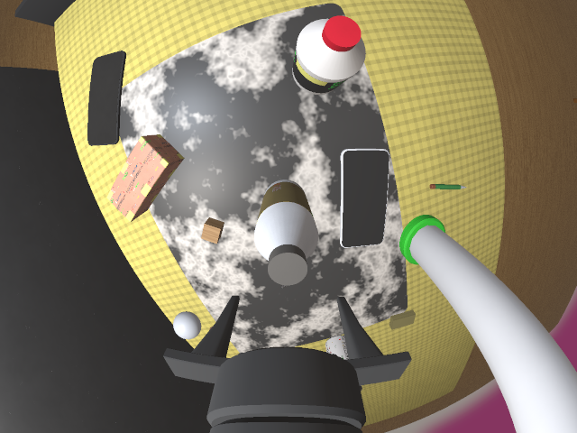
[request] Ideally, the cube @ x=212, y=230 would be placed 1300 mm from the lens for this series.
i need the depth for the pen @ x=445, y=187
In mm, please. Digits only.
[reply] 325
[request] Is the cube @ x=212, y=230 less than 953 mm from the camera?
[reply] yes
